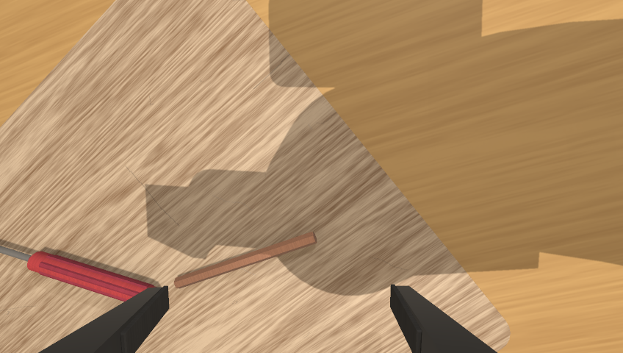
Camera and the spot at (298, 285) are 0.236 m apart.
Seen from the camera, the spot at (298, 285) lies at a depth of 0.236 m.
